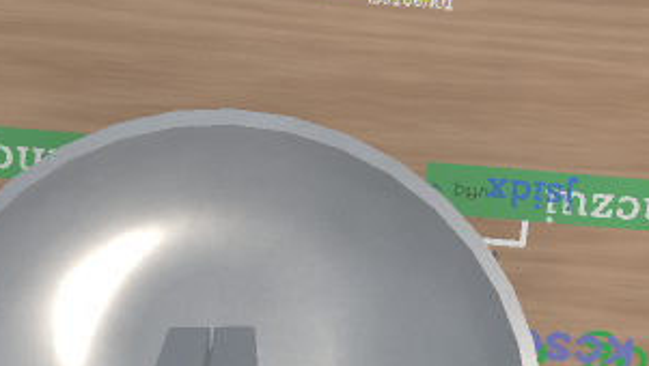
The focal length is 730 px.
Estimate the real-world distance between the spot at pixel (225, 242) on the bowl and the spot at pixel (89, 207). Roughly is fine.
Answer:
0.03 m
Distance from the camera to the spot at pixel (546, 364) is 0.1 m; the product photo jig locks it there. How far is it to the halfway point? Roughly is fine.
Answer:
0.05 m
